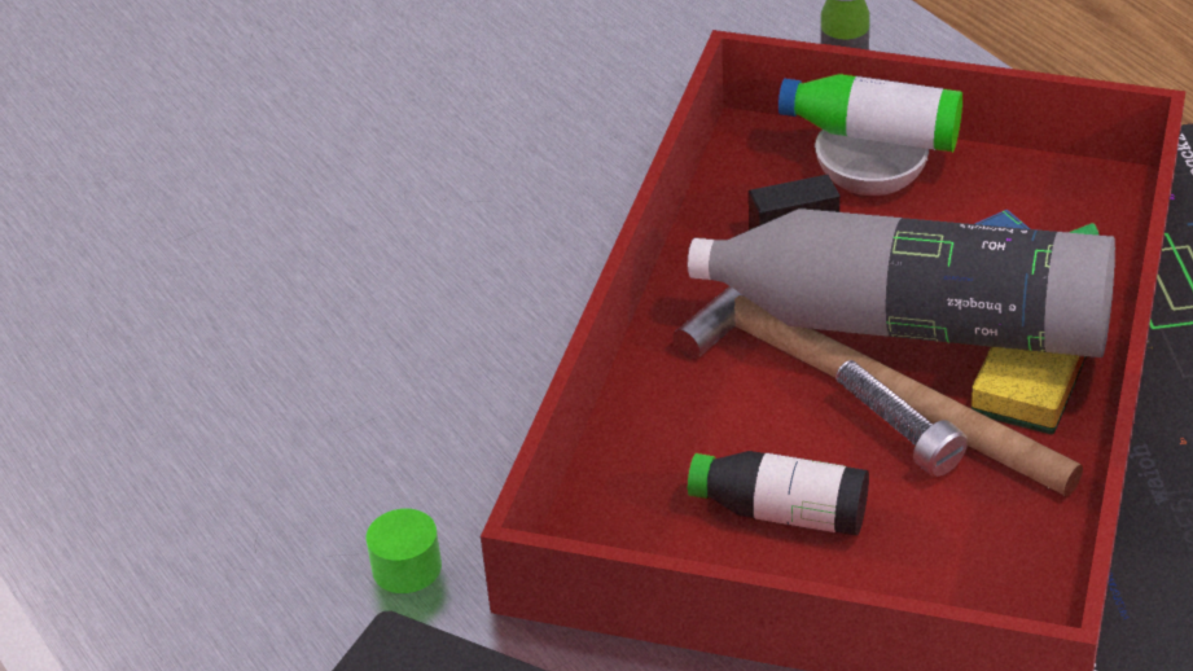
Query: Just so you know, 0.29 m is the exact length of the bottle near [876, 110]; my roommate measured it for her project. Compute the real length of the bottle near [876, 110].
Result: Based on your figure, 0.29 m.
